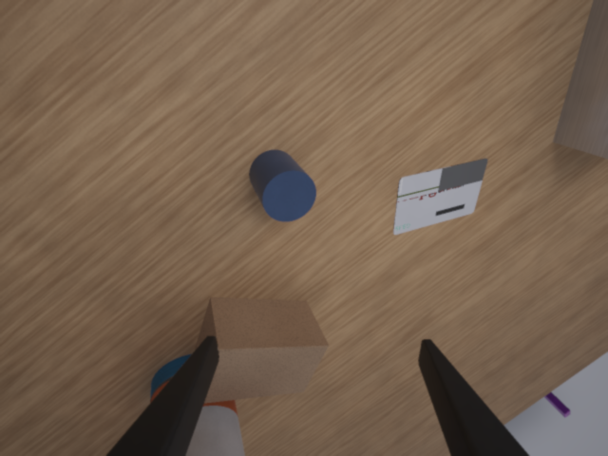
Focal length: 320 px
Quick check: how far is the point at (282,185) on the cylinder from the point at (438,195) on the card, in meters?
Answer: 0.157 m
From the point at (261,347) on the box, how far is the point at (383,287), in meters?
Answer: 0.142 m
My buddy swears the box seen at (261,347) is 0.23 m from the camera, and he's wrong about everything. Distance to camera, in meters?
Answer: 0.216 m
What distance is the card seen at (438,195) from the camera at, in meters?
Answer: 0.269 m
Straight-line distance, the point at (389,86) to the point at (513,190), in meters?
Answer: 0.182 m
